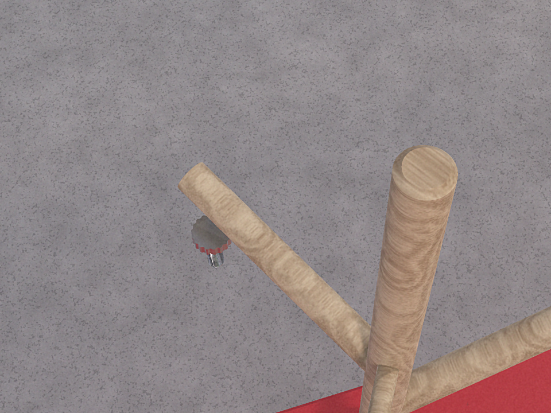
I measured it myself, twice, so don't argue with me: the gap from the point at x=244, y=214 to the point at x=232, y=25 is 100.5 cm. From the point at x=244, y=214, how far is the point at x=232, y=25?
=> 100.5 cm
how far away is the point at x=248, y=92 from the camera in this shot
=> 119.6 cm
